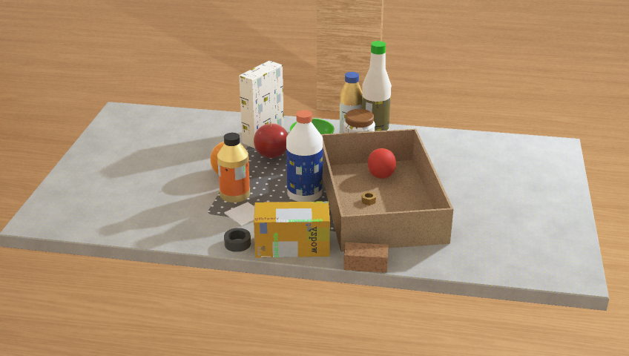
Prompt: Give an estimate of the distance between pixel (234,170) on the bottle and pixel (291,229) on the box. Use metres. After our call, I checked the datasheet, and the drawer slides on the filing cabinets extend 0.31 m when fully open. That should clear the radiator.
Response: 0.21

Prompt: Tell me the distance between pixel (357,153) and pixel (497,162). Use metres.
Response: 0.3

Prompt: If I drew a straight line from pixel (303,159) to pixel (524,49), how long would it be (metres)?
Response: 3.25

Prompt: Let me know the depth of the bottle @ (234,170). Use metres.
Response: 1.65

